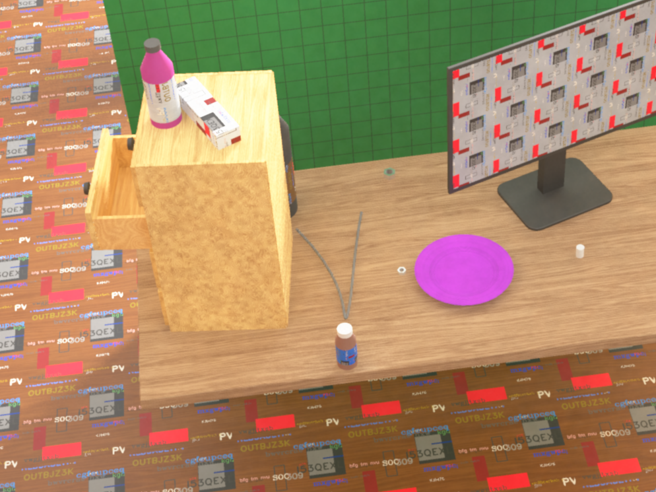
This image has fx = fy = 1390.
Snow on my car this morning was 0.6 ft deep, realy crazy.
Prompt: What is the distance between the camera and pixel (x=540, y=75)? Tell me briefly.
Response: The scene depth at pixel (x=540, y=75) is 9.4 ft.

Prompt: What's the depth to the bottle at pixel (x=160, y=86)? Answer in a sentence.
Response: The bottle at pixel (x=160, y=86) is at a depth of 8.5 ft.

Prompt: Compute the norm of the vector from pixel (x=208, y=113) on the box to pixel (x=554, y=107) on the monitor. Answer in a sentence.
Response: As the crow flies, pixel (x=208, y=113) on the box to pixel (x=554, y=107) on the monitor is 2.5 ft.

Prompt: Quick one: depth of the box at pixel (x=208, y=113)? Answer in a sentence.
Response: Along the camera's viewing axis, the box at pixel (x=208, y=113) is 8.6 ft out.

